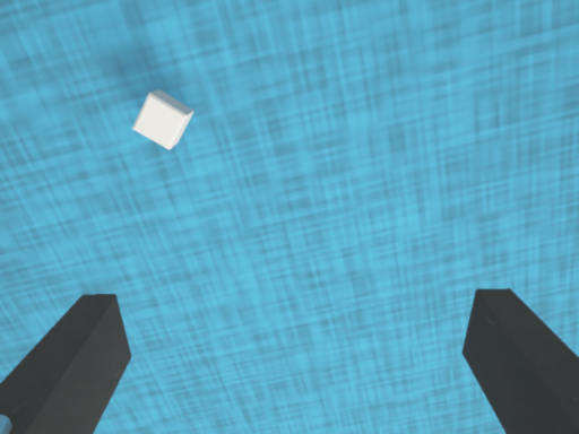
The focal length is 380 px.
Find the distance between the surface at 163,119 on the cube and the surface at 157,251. around 0.085 m
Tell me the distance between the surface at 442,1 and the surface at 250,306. around 0.2 m
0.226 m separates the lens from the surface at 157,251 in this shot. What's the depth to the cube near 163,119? around 0.179 m
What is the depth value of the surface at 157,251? 0.226 m
